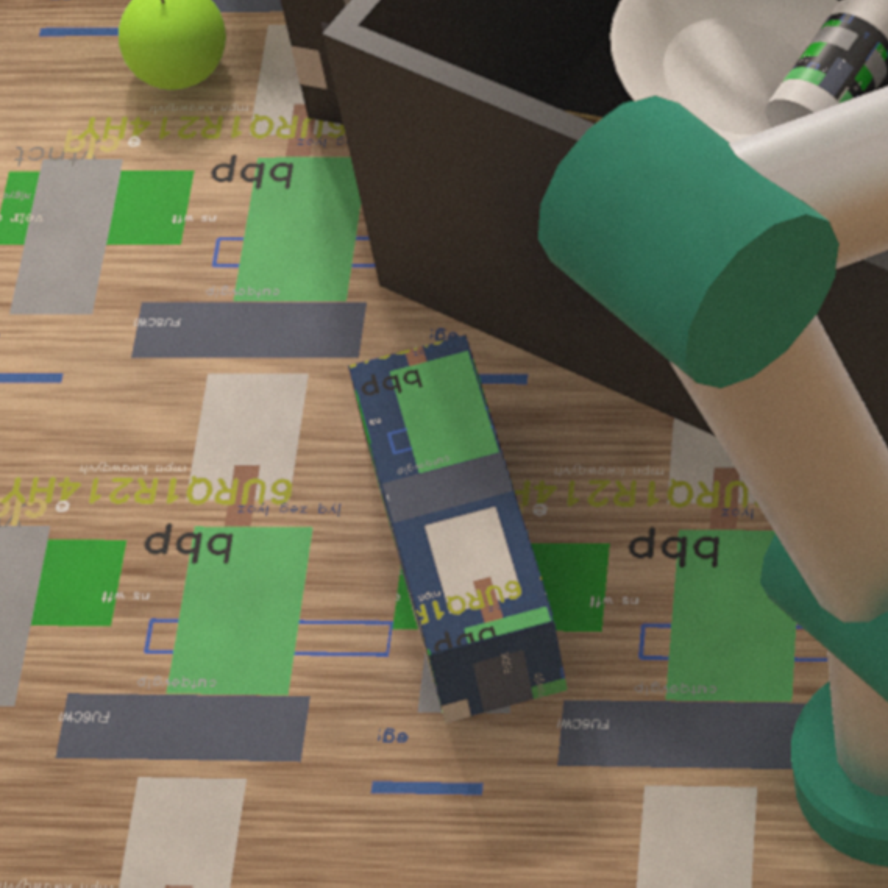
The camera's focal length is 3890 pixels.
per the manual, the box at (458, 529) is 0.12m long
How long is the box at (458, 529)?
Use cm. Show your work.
Actual size = 12.0 cm (from the question)
There's nothing to calculate: the length is 12.0 cm.
